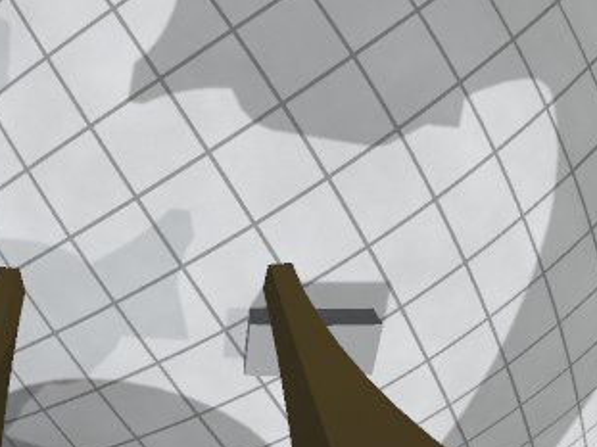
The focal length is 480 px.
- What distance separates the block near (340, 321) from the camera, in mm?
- Maybe 193 mm.
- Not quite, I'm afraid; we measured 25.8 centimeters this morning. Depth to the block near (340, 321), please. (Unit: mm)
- 258 mm, going by the figure you gave.
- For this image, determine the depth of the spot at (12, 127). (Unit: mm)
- Depth: 222 mm.
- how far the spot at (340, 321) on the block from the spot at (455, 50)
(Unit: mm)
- Straight line: 156 mm.
